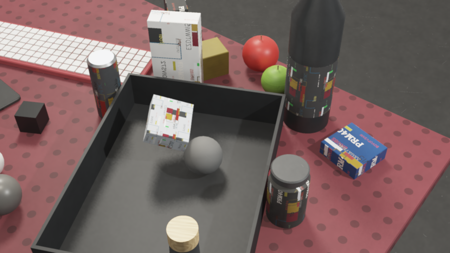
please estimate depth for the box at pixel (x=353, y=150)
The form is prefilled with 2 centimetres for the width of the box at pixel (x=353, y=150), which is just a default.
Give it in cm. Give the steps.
Actual span: about 8.9 cm
Edge pixels: (333, 134), (373, 165)
Span in pixels = sqrt((373 - 333)^2 + (165 - 134)^2) = 51 px
Focal length: about 560 px
Depth = focal length * actual span / span in pixels = 560 * 8.9 / 51 = 97.7 cm
